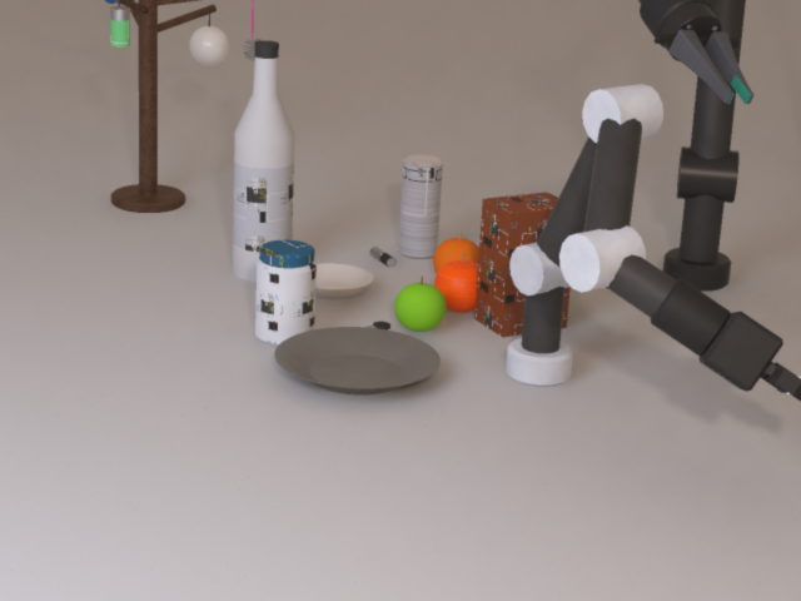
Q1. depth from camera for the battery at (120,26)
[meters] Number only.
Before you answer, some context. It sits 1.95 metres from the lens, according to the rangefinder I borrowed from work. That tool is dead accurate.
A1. 1.95

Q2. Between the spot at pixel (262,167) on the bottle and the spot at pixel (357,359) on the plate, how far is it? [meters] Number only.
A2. 0.29

